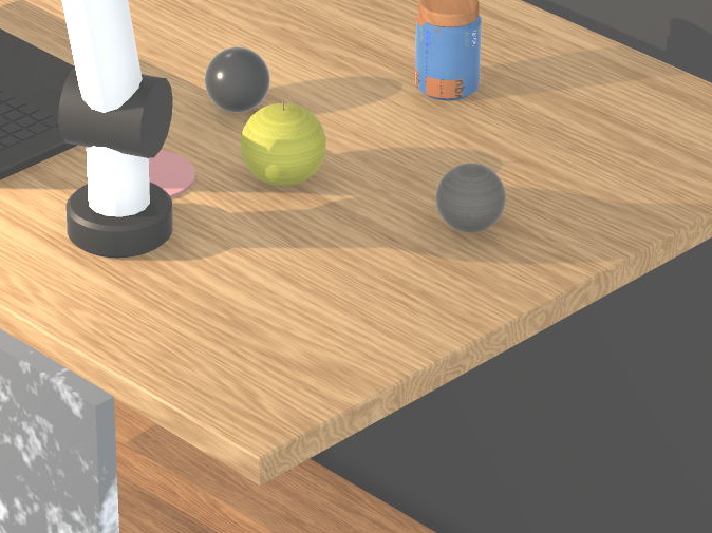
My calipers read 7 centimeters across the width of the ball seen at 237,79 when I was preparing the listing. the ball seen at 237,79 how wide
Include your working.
Real span = 7.0 cm (from the question)
So the width is 7.0 cm.
